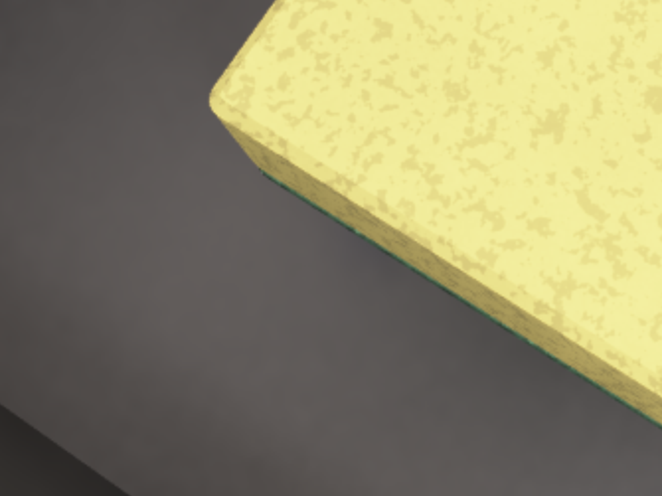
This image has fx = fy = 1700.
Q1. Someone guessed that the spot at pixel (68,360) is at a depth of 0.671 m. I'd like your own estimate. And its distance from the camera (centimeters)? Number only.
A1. 34

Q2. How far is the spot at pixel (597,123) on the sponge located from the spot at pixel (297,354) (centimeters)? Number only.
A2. 12

